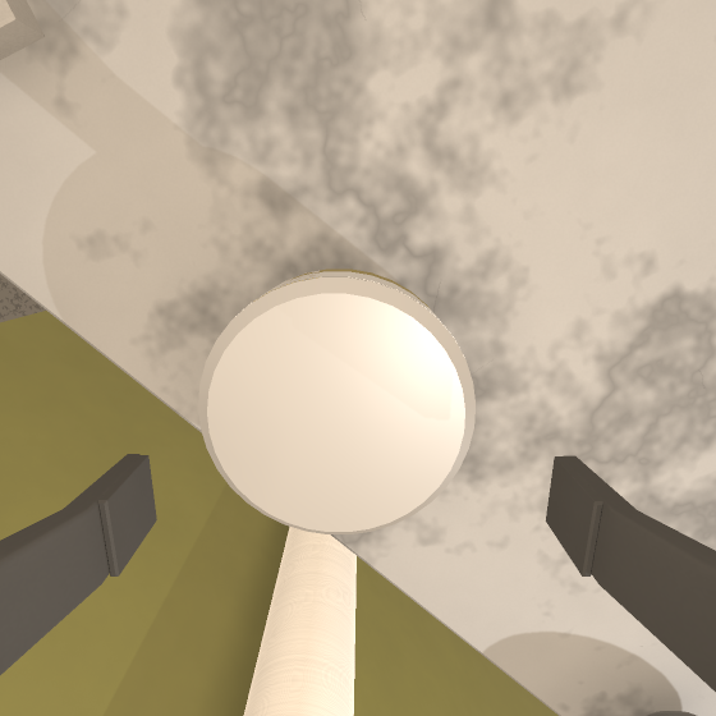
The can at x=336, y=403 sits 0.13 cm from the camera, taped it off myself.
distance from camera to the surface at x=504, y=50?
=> 0.14 m
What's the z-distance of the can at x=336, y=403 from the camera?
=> That 0.13 cm doesn't fit this picture. I'd estimate 0.134 m.
